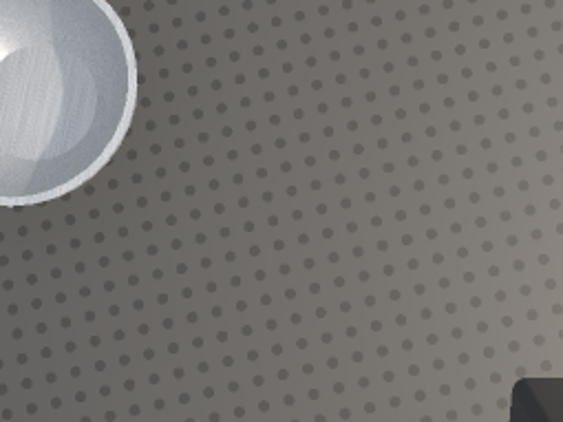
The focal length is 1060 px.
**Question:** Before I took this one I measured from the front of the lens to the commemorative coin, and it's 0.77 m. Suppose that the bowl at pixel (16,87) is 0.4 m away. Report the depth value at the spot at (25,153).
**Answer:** 0.397 m.

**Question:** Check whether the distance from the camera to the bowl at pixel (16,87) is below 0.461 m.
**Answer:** Yes.

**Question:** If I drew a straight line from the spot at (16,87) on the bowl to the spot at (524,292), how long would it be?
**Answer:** 0.202 m.

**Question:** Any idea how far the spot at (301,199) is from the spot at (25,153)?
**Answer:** 0.104 m.

